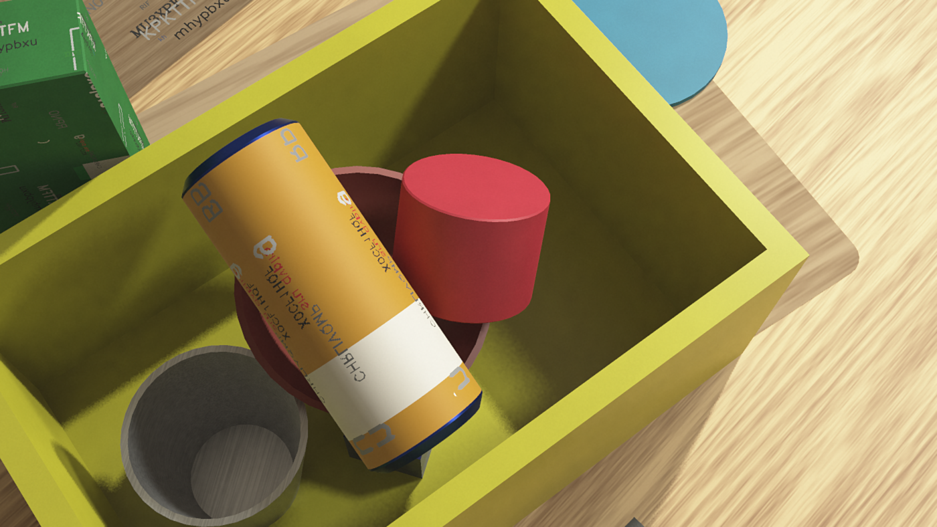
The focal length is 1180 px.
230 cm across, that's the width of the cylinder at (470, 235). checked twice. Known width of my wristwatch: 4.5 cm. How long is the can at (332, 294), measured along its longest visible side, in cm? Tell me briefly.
Maybe 13.3 cm.
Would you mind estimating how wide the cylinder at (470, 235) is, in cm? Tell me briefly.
I think there's been a mix-up: it looks like 5.7 cm, not 230 cm.
